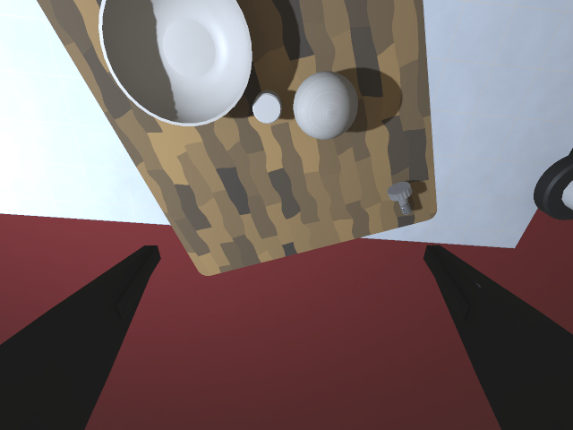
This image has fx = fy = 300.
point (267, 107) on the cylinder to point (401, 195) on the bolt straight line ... 0.193 m
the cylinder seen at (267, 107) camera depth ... 0.319 m
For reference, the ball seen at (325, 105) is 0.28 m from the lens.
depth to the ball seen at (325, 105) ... 0.28 m
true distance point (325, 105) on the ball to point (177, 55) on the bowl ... 0.166 m
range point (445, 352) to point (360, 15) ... 1.839 m
